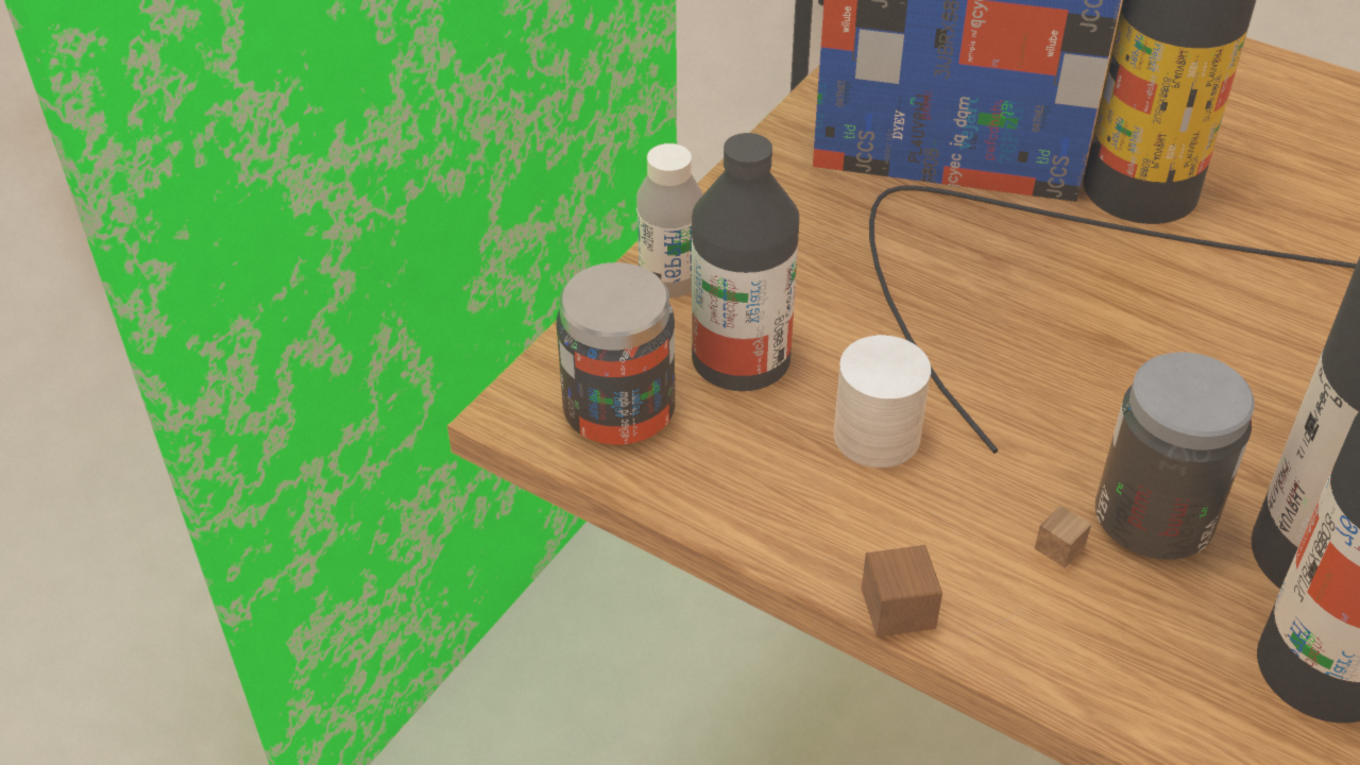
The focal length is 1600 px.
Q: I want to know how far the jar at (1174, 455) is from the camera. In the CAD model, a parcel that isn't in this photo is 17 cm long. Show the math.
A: True span ~ 12.6 cm
Edges: (1141, 553), (1207, 356)
Span in pixels = sqrt((1207 - 1141)**2 + (553 - 356)**2) = 208 px
Distance from the camera = focal length * true span / span in pixels = 1600 * 12.6 / 208 = 96.9 cm
